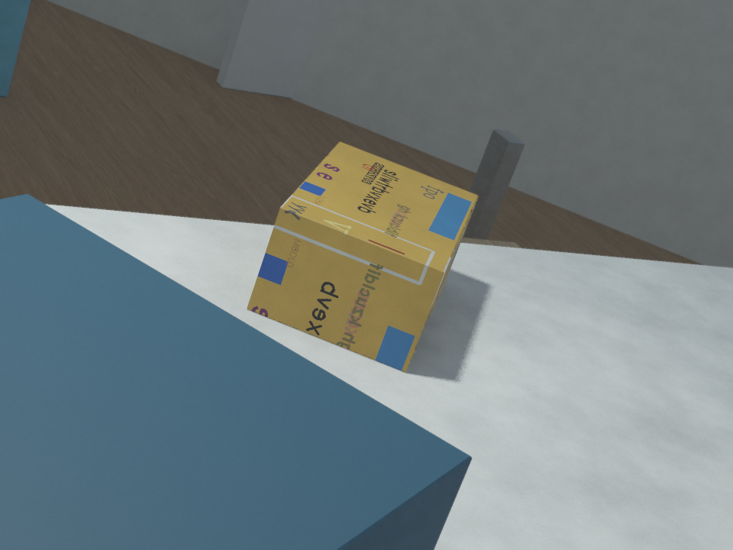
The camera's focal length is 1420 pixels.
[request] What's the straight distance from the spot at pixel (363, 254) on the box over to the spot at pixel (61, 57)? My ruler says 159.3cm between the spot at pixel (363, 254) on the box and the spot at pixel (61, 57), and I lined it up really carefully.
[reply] 159.3cm
